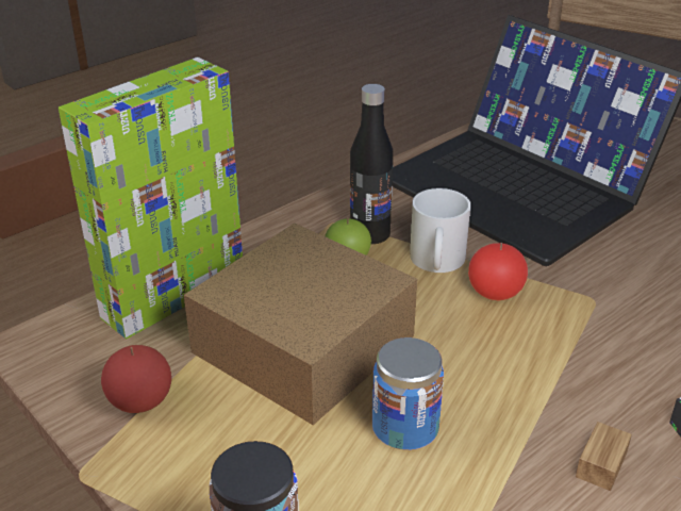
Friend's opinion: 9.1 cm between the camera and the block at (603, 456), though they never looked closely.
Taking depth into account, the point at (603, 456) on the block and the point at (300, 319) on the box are 35.8 cm apart.
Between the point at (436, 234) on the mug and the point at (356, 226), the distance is 11.6 cm.
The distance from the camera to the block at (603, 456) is 94.3 cm.
